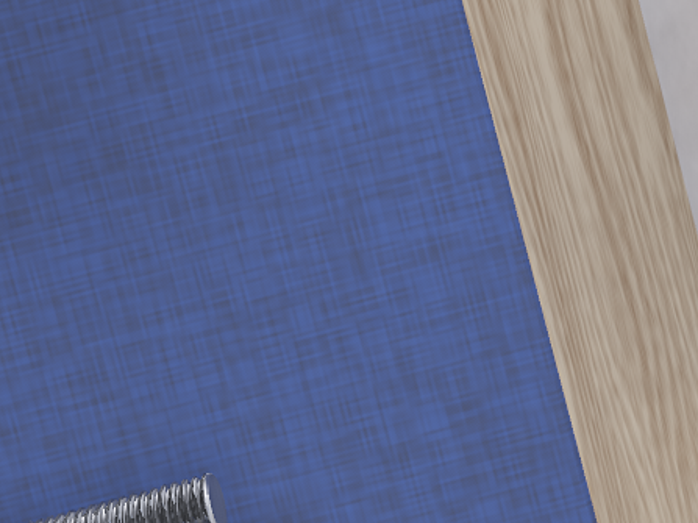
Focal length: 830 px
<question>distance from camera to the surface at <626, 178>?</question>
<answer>91.7cm</answer>
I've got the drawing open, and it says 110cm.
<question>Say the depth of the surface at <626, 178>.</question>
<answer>110cm</answer>
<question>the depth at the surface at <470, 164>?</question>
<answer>26.1cm</answer>
